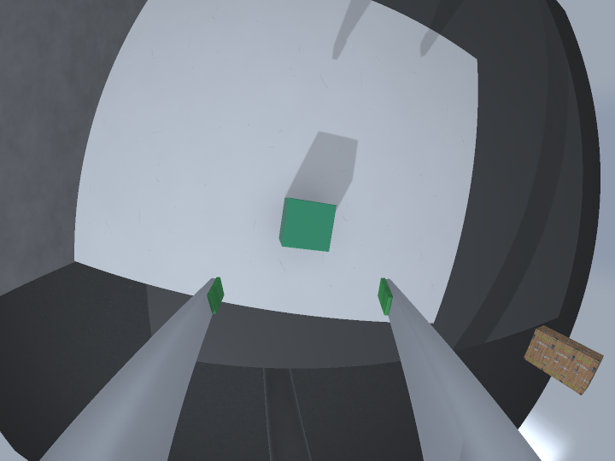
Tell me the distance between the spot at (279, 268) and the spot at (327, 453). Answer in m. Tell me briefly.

1.983 meters or so.

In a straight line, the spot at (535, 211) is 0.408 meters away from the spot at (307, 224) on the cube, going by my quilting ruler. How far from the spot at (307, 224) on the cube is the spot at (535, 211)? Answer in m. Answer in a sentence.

I get 0.408 meters.

